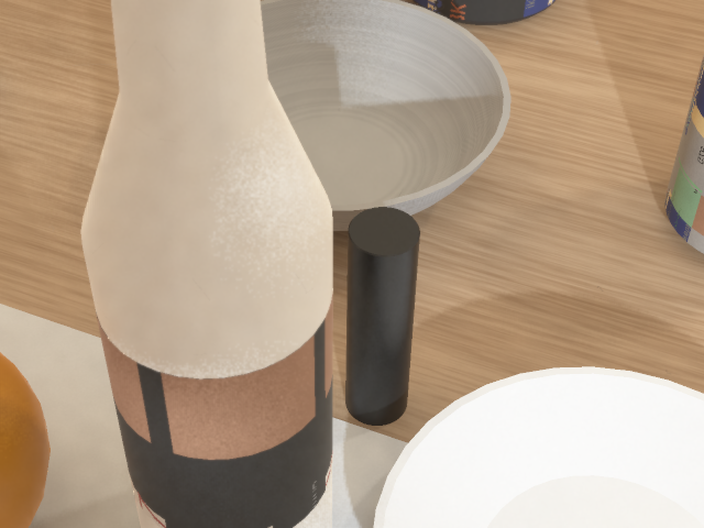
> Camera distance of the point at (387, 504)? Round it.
37 centimetres
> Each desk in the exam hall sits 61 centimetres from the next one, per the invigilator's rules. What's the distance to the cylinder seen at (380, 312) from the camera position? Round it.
37 centimetres
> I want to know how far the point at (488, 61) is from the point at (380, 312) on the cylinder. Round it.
17 centimetres
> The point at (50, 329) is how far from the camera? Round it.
44 centimetres
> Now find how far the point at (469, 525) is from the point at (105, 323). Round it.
15 centimetres
